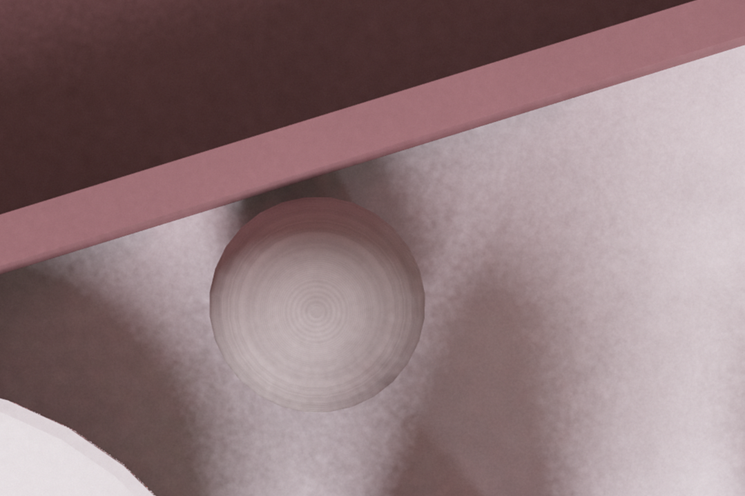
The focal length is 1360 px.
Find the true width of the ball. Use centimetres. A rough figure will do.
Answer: 5 centimetres
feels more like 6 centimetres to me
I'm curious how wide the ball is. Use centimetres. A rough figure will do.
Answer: 5 centimetres
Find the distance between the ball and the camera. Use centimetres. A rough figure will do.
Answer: 31 centimetres
